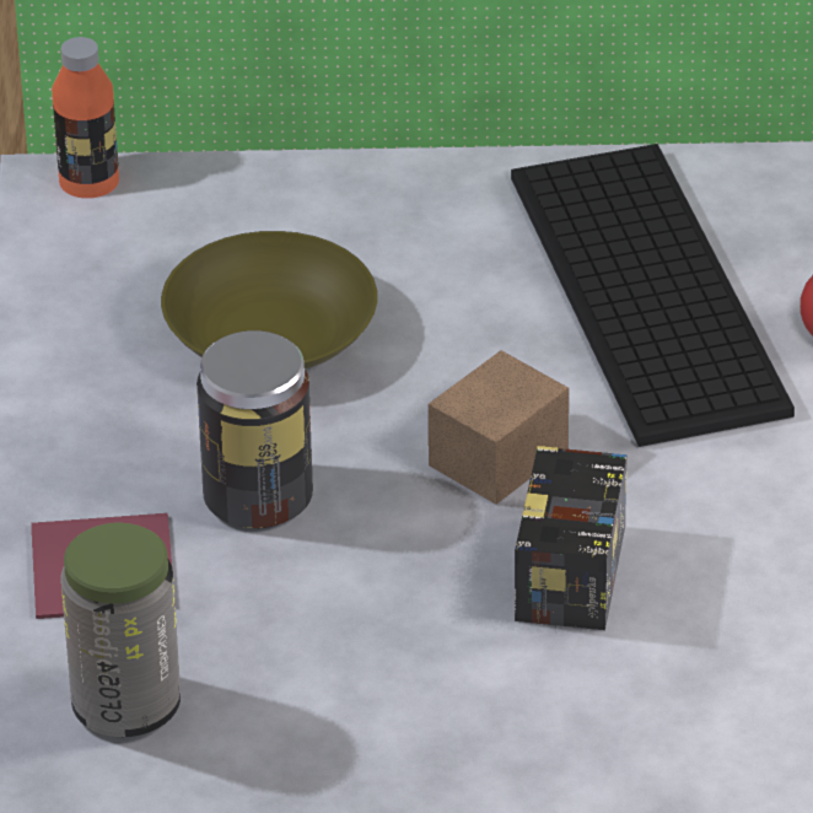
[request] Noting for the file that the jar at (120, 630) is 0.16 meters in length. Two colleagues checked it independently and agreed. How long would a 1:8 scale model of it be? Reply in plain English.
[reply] Going by the figure you gave, it's 0.02 meters.
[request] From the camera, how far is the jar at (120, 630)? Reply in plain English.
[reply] The depth is 3.3 meters.
